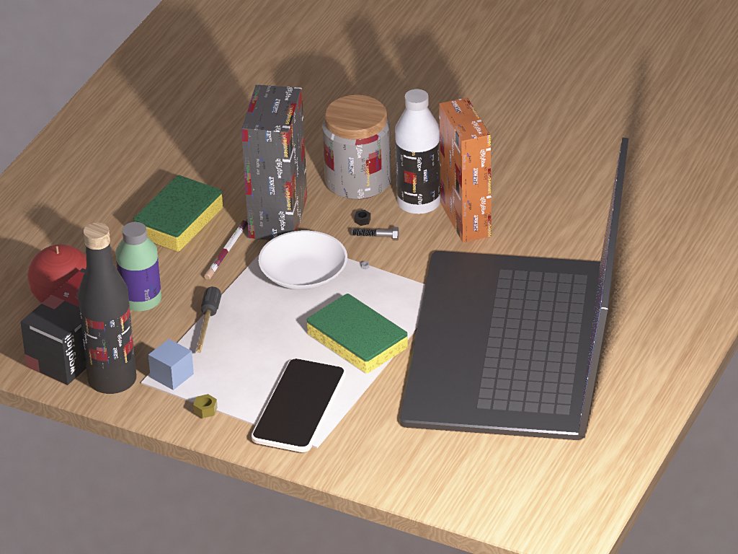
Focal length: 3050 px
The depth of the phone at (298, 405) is 368 cm.
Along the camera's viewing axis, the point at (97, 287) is 362 cm out.
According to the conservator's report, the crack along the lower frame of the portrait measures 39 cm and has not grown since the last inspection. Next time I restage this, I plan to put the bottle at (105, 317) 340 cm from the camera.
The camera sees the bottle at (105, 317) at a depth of 364 cm.
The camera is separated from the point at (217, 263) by 389 cm.
